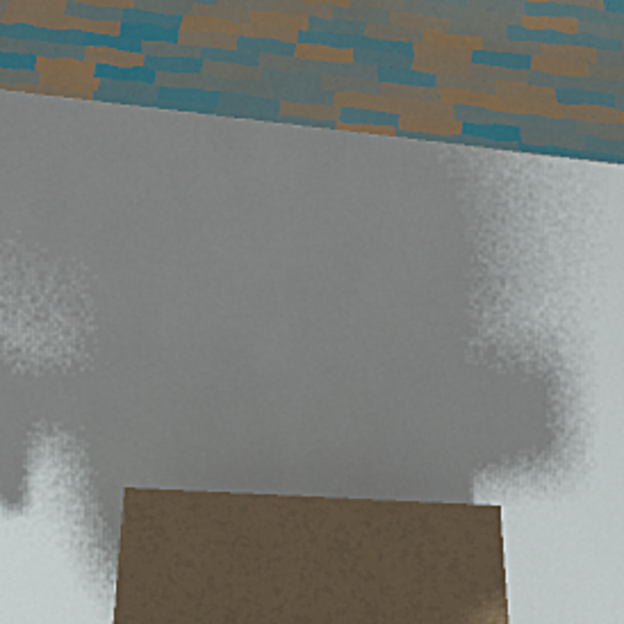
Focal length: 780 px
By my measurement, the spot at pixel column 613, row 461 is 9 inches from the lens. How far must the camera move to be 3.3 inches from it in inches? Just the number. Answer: 5.7
